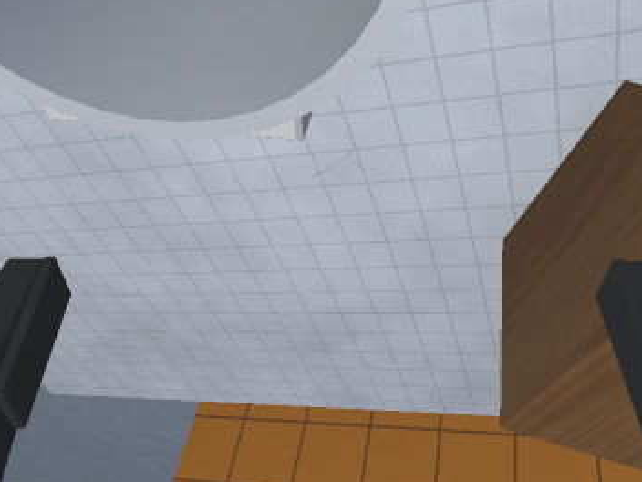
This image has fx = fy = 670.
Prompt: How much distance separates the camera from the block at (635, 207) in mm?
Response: 151

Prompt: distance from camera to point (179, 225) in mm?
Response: 260

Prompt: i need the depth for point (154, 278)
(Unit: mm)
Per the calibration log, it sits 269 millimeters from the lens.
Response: 269

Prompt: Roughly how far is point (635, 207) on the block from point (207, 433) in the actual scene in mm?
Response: 456

